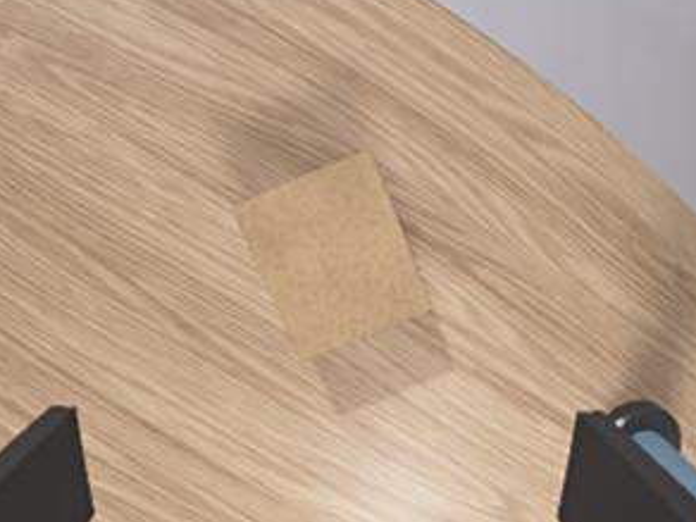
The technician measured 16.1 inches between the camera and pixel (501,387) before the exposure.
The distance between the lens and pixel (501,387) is 16.1 inches.
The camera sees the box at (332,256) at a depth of 13.5 inches.
